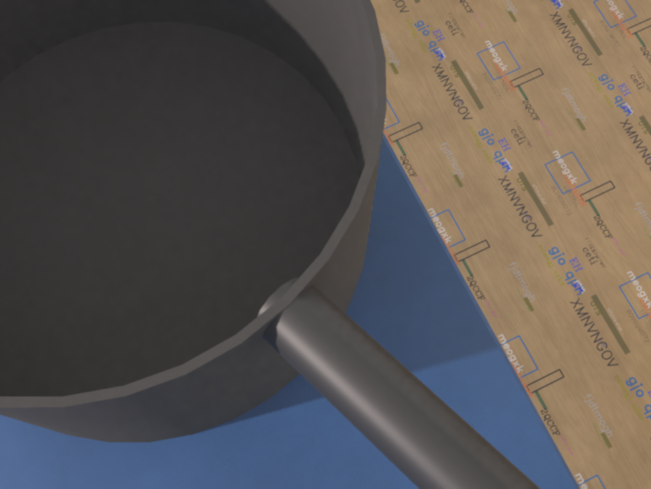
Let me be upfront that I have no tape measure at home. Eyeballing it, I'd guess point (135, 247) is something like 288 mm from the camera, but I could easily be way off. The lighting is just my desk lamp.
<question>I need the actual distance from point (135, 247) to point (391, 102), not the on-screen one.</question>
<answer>Around 773 mm.</answer>
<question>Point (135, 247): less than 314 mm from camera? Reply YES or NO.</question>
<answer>NO</answer>
